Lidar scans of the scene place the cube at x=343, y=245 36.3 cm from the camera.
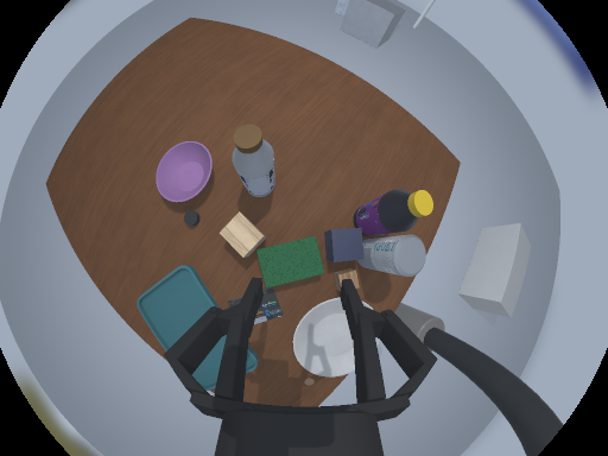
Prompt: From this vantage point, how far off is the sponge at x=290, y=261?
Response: It's 36.3 cm away.

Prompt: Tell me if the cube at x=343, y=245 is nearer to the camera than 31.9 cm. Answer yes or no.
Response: no

